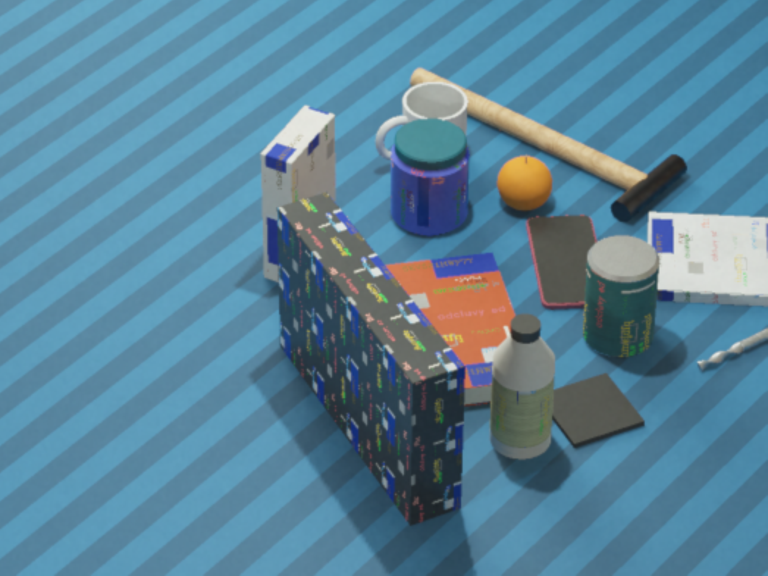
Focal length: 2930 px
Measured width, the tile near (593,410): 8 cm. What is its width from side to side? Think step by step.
Real span ~ 8.0 cm (as stated)
No estimate is needed, so the answer is 8.0 cm.
